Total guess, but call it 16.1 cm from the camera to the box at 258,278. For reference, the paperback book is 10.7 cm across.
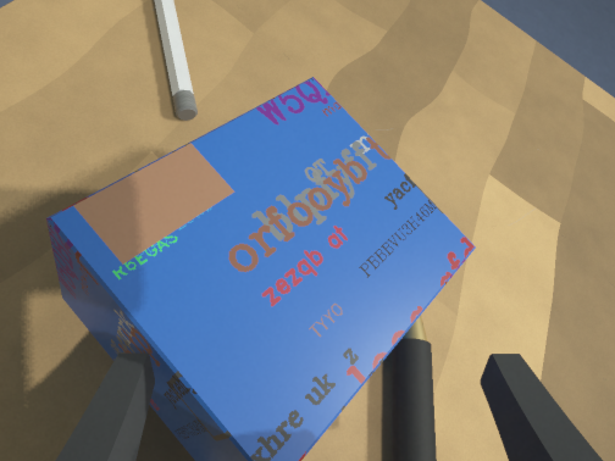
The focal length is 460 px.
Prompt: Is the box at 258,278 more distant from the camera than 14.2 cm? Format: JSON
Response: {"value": false}

